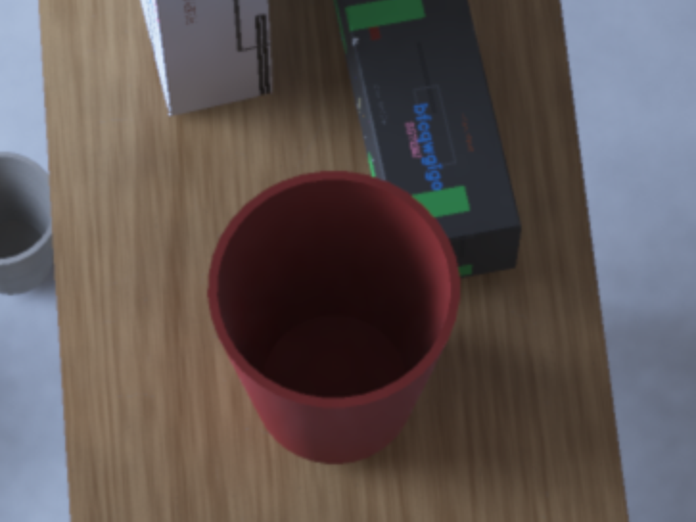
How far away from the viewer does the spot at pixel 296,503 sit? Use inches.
39.5
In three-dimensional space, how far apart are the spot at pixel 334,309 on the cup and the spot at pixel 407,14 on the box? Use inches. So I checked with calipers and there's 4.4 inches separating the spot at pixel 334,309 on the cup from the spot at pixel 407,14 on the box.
4.4
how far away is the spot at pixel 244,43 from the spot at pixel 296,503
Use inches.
6.6
